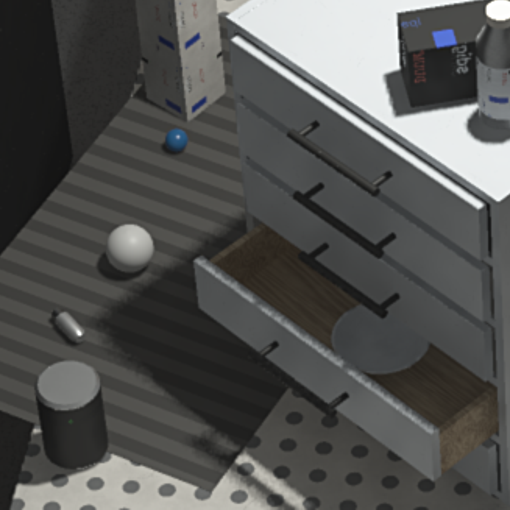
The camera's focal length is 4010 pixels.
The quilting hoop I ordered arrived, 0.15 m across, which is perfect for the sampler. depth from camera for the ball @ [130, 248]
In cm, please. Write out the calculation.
True size ≈ 5.3 cm
Edges: (106, 248), (152, 248)
Apparent size = 152 − 106 = 46 px
Depth = focal length × true size / apparent size = 4010 × 5.3 / 46 = 462.0 cm
